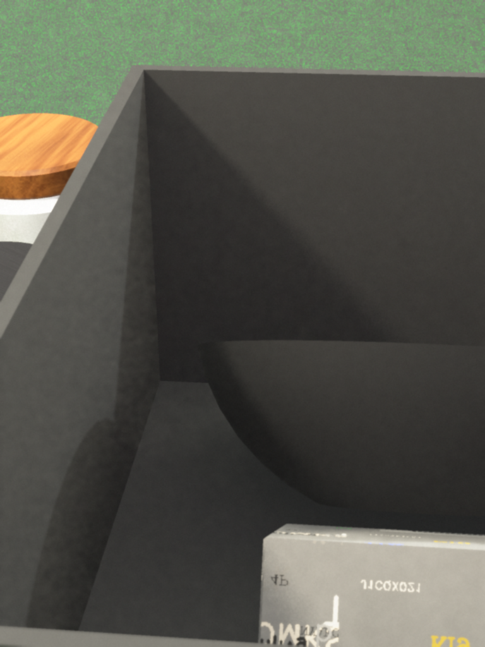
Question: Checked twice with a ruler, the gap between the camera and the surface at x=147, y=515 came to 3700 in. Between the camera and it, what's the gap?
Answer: I think there's been a mix-up: it looks like 26.3 in, not 3700 in.

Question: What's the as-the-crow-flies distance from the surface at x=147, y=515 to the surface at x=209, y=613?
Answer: approximately 2.9 in

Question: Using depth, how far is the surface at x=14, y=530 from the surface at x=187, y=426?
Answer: approximately 9.5 in

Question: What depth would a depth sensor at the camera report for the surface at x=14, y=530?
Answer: approximately 19.6 in

